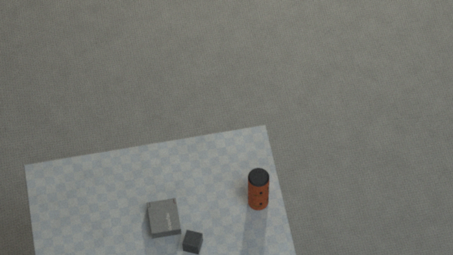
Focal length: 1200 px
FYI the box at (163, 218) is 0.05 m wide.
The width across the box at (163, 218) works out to 0.05 m.
